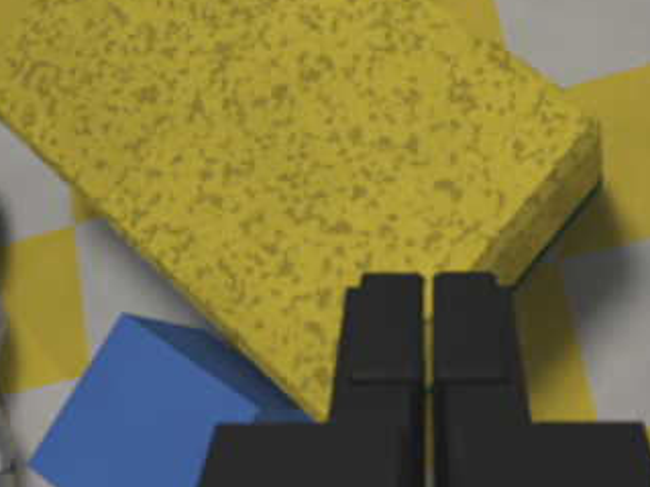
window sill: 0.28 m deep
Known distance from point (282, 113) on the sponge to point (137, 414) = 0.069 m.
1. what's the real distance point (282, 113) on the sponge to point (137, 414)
0.069 m
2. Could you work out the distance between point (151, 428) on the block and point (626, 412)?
Around 0.102 m
